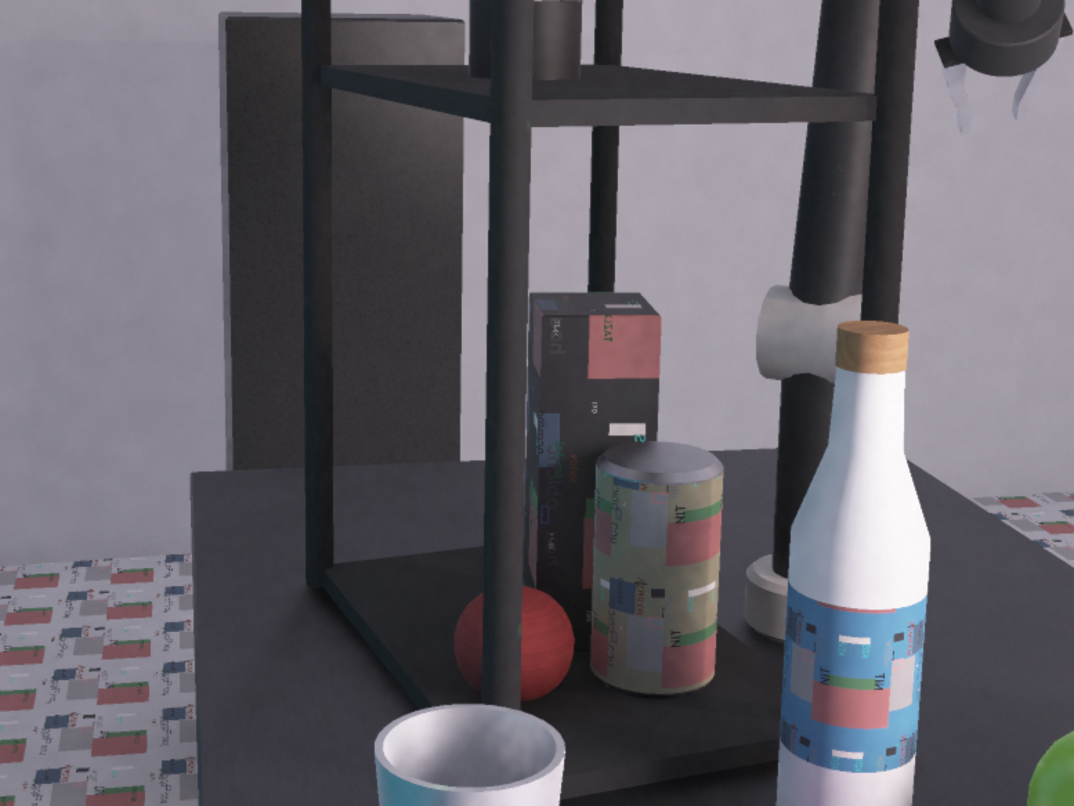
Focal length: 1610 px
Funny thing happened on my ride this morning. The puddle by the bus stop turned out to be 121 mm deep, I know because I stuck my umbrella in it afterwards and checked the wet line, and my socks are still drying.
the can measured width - 64 mm
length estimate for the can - 132 mm
